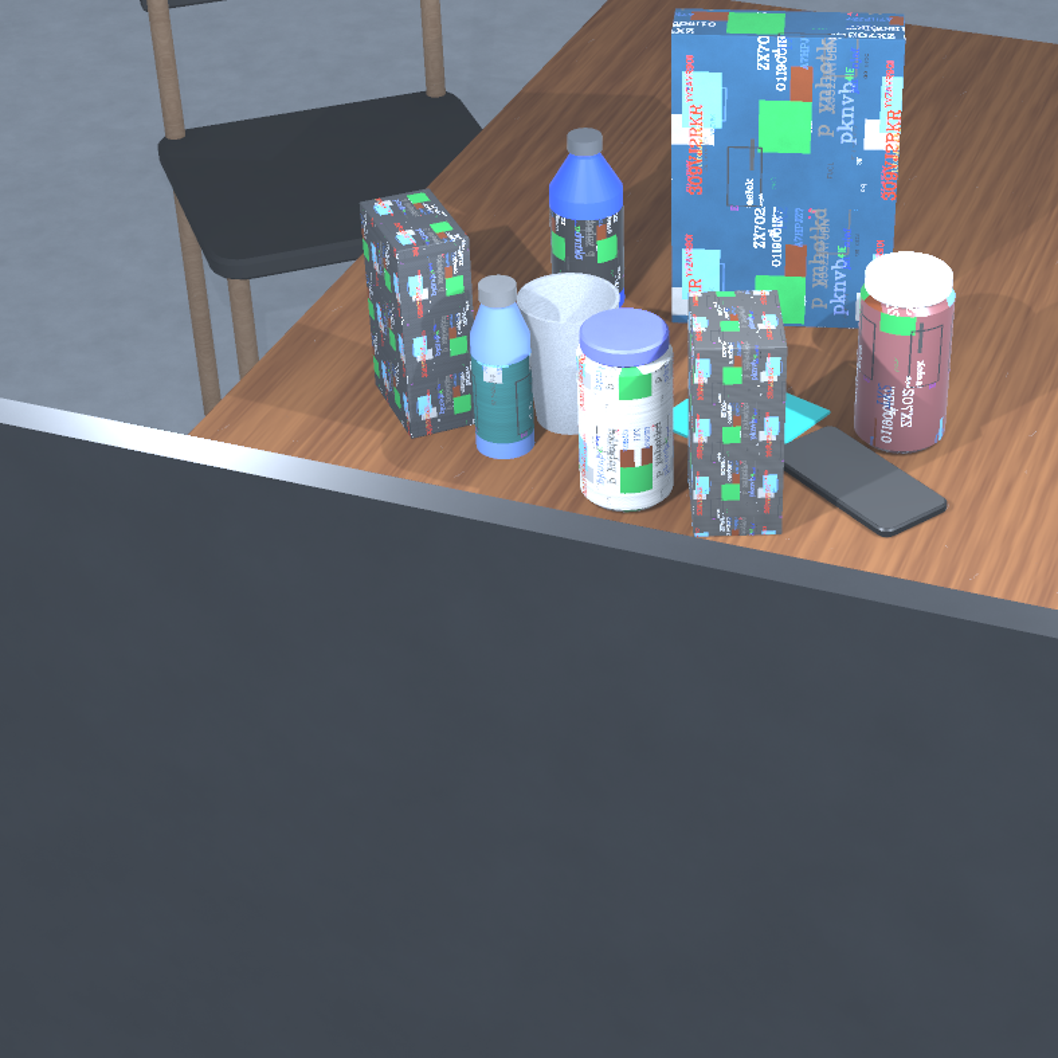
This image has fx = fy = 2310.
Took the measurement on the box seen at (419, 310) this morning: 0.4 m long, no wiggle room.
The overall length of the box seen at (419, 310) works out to 0.4 m.
